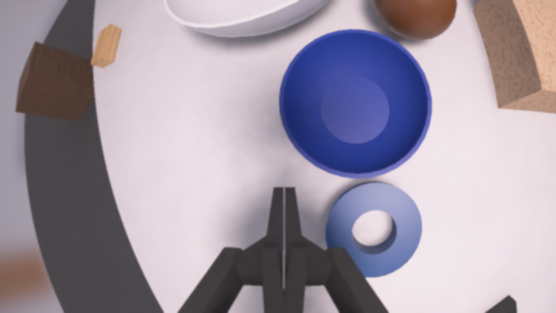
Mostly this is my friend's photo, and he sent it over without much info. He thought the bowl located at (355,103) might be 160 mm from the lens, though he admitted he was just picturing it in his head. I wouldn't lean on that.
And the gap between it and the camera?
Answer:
164 mm
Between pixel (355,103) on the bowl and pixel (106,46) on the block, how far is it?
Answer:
345 mm
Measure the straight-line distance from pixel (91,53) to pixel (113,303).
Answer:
2227 mm
